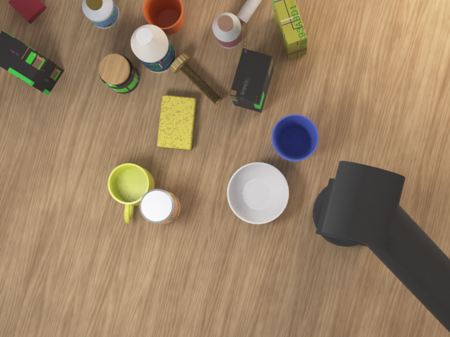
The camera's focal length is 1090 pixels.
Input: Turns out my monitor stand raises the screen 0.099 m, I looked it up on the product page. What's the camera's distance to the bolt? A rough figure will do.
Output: Approximately 2.2 m
